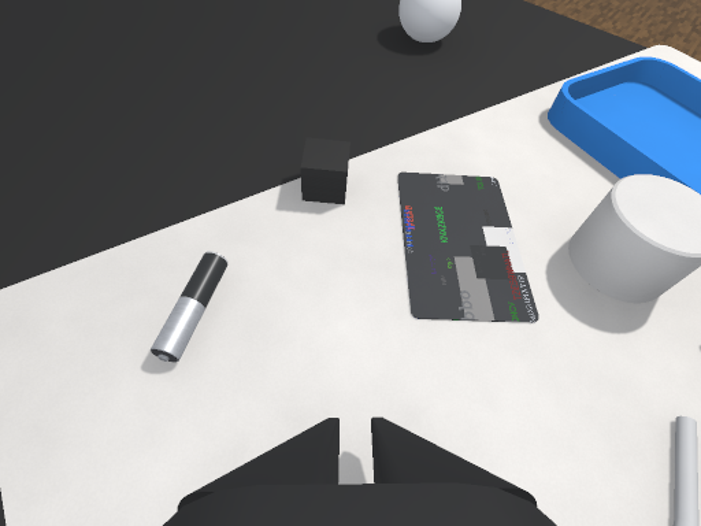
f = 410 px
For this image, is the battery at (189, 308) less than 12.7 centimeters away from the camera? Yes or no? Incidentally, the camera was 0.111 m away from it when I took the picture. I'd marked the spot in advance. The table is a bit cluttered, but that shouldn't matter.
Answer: yes
